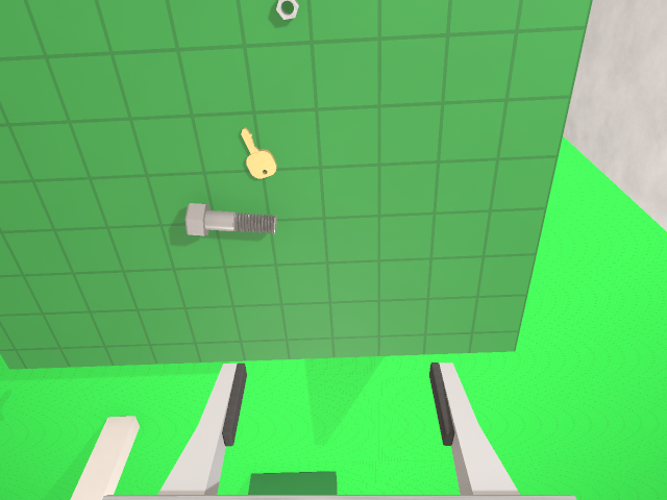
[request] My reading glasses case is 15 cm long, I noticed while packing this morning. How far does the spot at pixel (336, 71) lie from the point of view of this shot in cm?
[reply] Estimated at 34 cm.
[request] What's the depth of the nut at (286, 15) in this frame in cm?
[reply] 31 cm from the camera.
